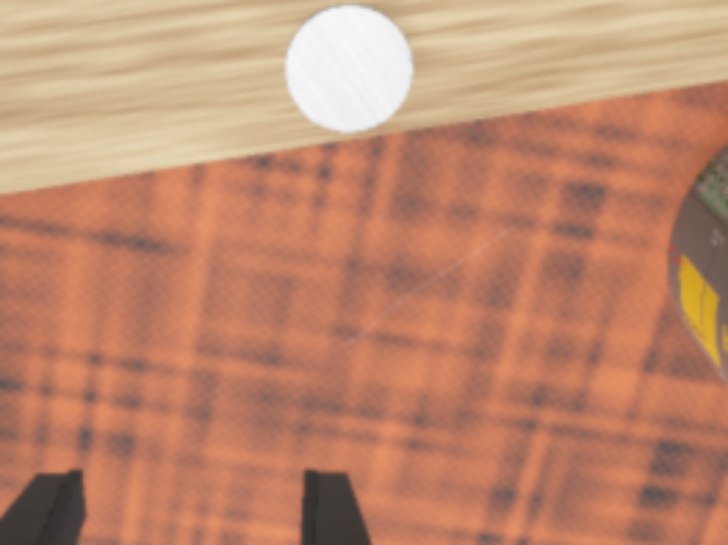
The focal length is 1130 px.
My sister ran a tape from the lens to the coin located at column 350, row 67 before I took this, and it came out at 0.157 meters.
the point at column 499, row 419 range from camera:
0.184 meters.
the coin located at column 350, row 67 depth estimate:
0.157 meters.
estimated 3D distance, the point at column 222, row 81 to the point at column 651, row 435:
0.09 meters.
